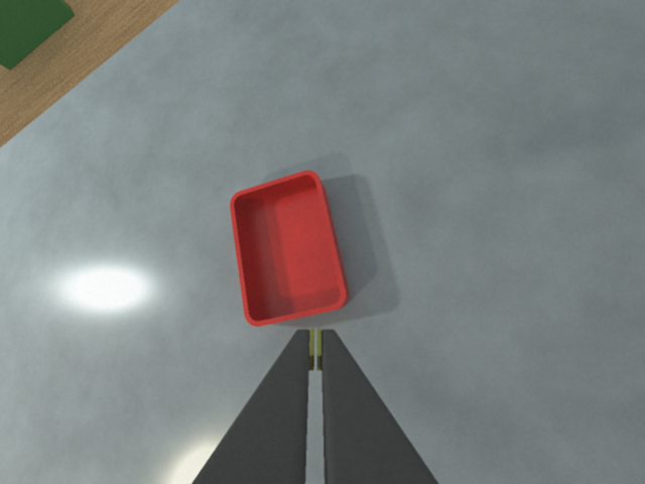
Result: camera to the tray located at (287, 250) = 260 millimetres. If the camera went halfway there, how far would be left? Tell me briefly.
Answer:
That would be 130 millimetres.
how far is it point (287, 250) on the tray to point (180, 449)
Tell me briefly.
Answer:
I get 202 millimetres.
